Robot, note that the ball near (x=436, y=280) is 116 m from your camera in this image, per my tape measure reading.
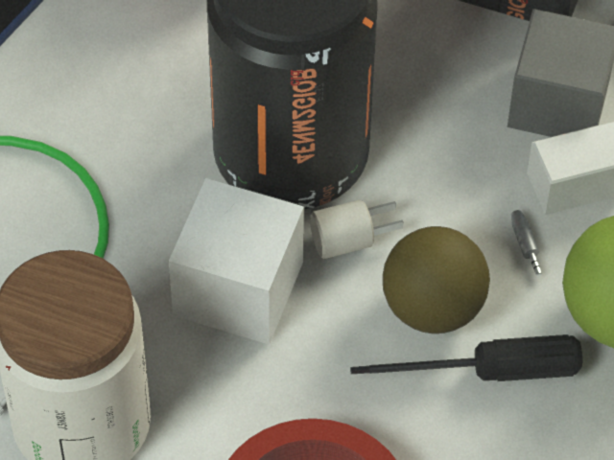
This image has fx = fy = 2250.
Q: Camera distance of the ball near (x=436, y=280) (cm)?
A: 116 m can't be right. It looks like about 116 cm.
